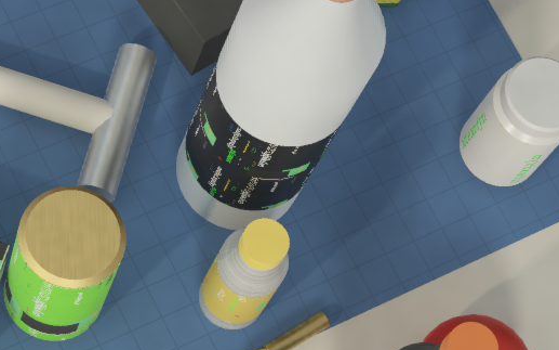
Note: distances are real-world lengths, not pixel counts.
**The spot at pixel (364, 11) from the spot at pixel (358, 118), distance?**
11in

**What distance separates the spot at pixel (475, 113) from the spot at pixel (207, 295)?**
9in

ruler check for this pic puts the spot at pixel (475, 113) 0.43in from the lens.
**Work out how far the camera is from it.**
It looks closer to 54in, so I'd double-check that 0.43in.

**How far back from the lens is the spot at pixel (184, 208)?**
52in

